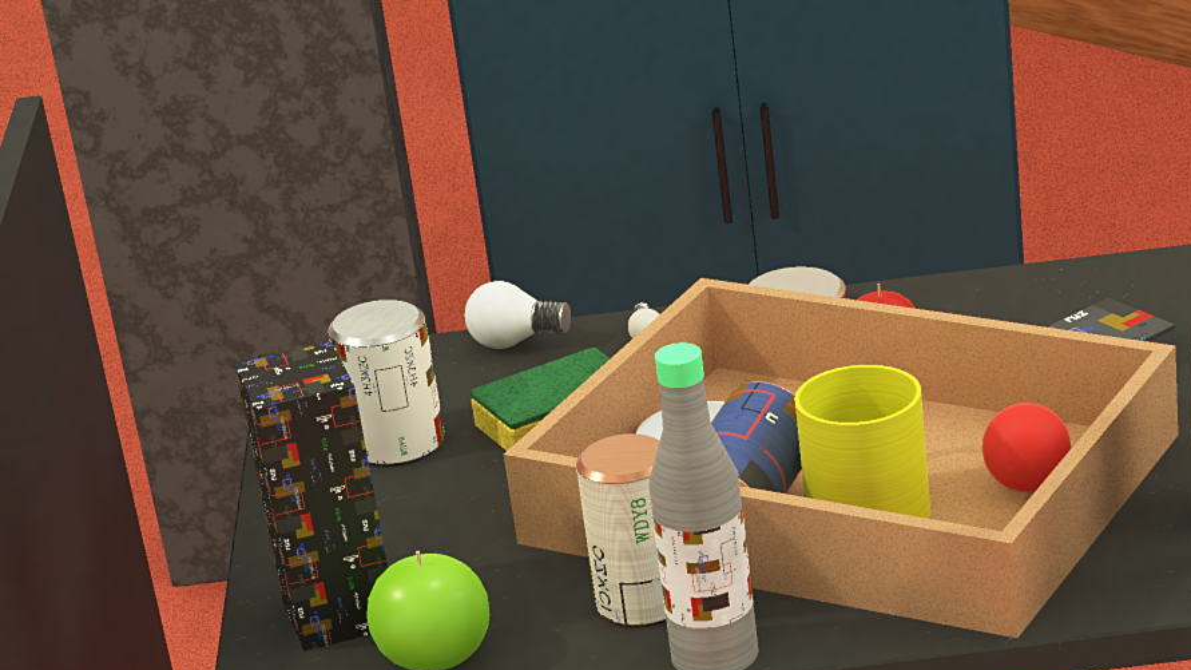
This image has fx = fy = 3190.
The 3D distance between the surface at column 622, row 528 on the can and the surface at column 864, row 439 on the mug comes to 0.6 ft.
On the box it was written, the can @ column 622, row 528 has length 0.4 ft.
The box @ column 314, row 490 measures 0.2 ft across.
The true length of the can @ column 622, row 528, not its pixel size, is 0.4 ft.
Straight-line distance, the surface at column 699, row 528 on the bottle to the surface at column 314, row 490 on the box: 0.8 ft.
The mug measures 0.3 ft across.
